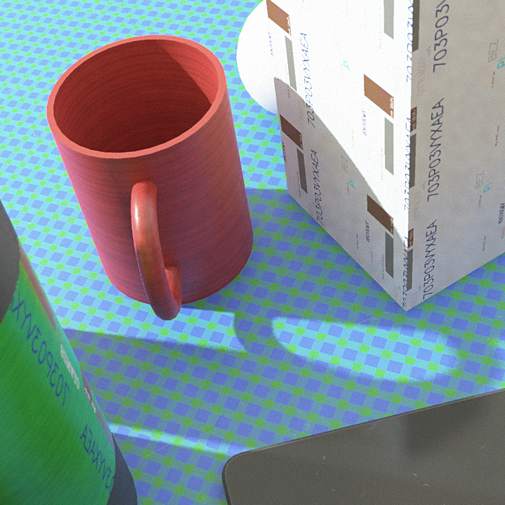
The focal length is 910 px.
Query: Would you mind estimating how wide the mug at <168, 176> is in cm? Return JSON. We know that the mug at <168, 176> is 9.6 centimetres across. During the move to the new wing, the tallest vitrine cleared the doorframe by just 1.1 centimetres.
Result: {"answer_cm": 9.6}
